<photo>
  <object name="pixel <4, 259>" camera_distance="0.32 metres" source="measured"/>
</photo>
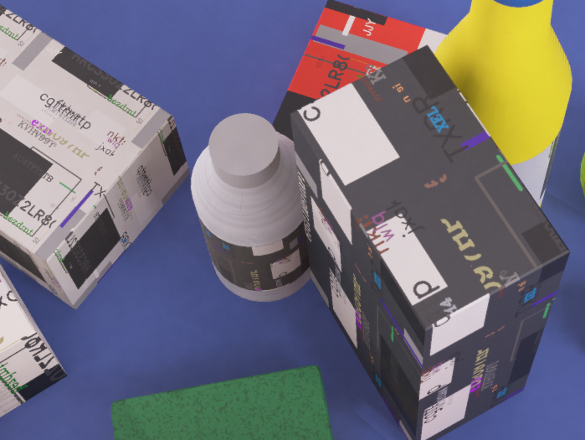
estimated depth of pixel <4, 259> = 0.32 metres.
